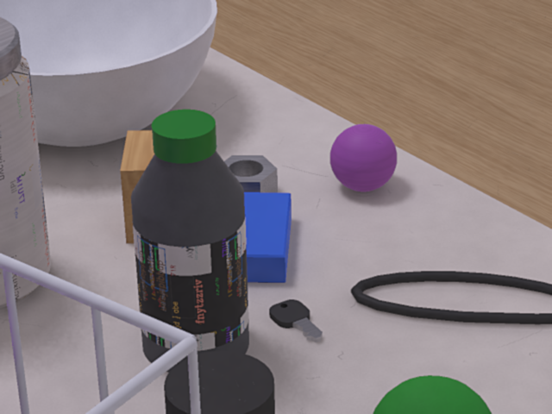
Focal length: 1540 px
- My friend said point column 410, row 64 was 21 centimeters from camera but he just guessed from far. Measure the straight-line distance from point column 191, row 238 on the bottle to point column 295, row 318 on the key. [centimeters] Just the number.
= 9.9
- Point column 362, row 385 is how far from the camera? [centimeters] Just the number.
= 75.2
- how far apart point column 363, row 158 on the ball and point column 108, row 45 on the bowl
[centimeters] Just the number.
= 24.3
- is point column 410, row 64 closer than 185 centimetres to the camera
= No
